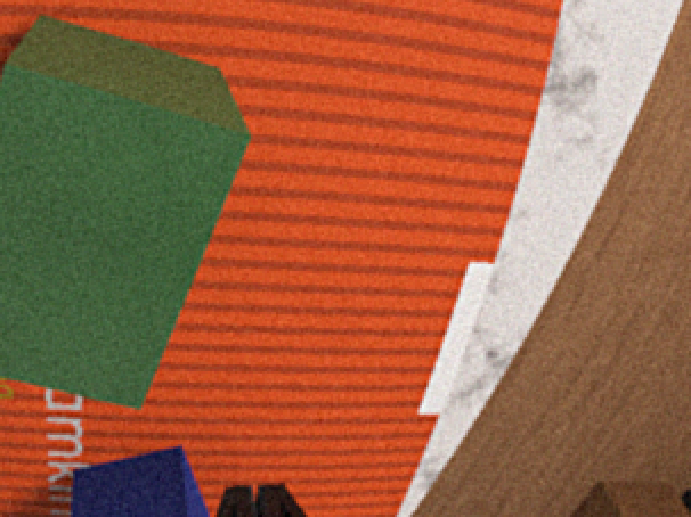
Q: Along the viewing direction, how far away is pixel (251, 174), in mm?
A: 209
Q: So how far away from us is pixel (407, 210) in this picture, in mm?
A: 230
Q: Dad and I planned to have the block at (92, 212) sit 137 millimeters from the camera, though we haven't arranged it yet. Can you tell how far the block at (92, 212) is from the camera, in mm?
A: 141
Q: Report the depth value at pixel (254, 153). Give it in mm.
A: 206
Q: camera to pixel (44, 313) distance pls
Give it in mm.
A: 150
